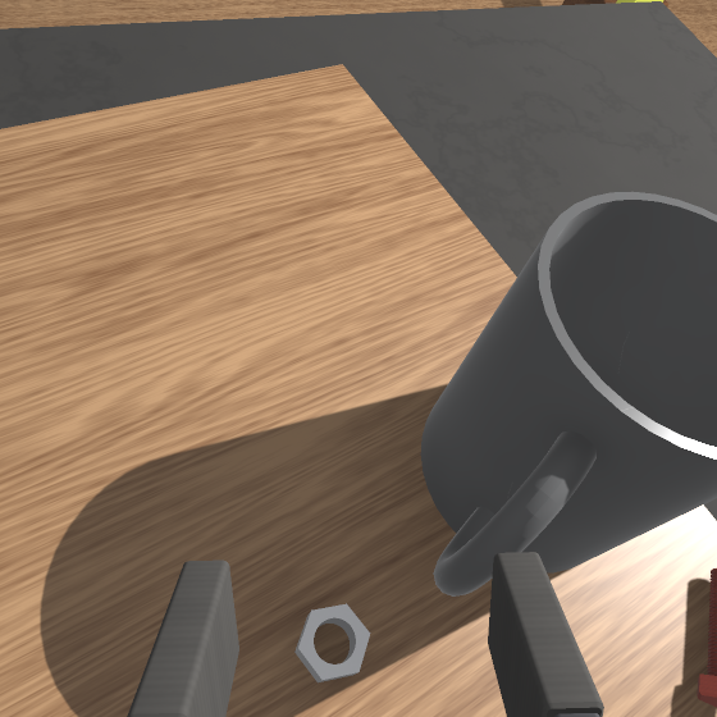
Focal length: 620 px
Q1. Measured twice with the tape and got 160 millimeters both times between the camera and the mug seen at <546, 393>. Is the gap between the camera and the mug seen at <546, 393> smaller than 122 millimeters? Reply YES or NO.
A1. NO

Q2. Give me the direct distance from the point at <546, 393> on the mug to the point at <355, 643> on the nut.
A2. Roughly 104 millimeters

